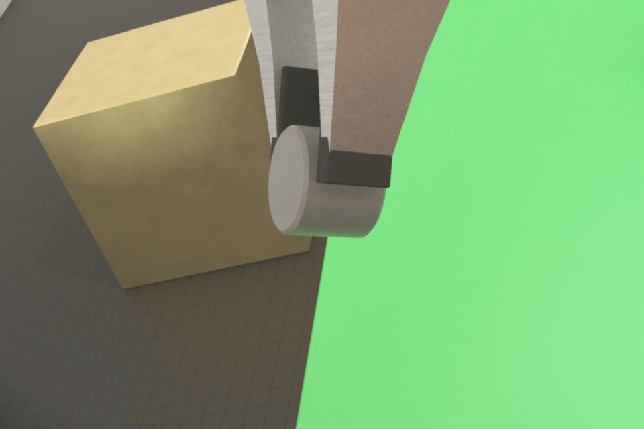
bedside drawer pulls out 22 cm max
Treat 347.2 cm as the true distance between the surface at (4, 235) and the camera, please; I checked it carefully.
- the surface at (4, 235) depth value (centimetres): 347.2
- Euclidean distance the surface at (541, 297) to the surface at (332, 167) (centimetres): 43.1
